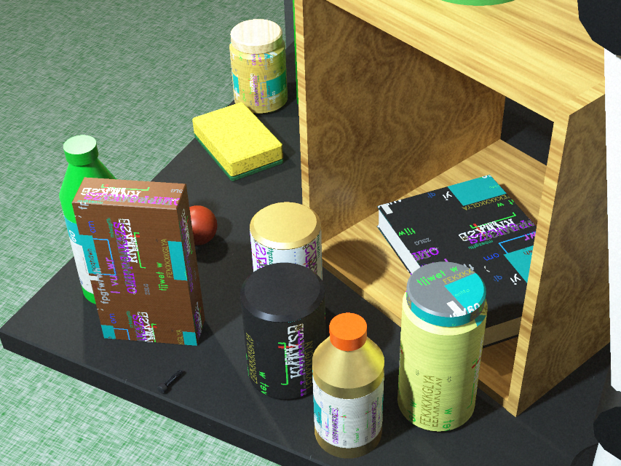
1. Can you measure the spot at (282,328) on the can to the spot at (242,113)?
About 43.9 centimeters
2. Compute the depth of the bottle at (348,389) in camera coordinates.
About 79.1 centimeters
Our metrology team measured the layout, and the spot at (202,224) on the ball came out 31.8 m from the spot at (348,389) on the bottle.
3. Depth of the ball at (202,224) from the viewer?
About 103.9 centimeters
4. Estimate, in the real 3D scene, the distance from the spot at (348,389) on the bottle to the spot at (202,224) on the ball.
Roughly 31.8 centimeters. The 31.8 m figure must have the wrong number or unit.
